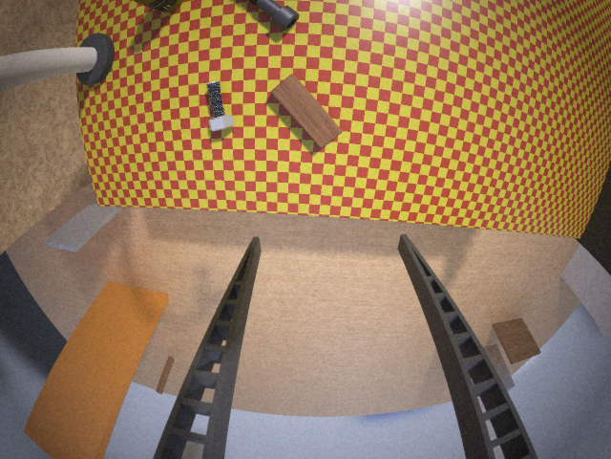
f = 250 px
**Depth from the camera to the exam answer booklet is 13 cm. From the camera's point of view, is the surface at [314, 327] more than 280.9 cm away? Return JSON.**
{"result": false}

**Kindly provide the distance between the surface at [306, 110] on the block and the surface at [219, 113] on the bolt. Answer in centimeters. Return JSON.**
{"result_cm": 11.5}

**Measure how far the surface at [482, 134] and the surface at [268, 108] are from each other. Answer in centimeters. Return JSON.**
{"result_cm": 32.9}

